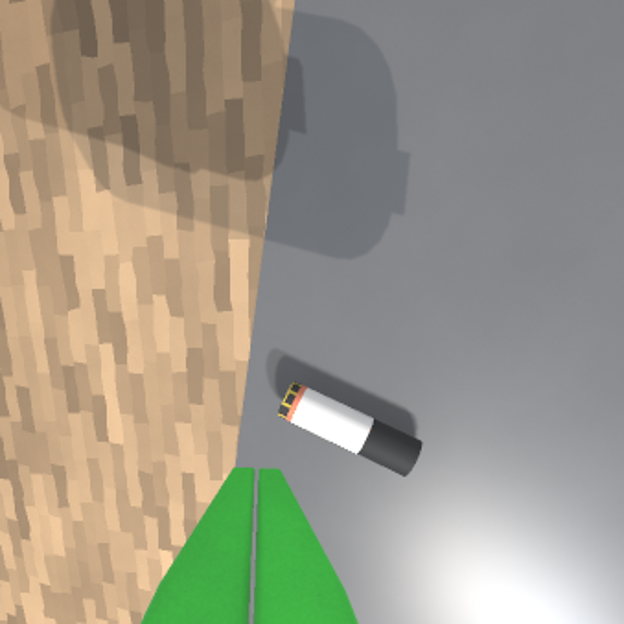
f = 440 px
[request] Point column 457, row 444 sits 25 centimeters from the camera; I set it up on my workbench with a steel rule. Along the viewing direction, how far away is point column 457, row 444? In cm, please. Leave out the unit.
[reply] 25
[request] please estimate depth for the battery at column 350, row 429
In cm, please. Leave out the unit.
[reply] 23.6
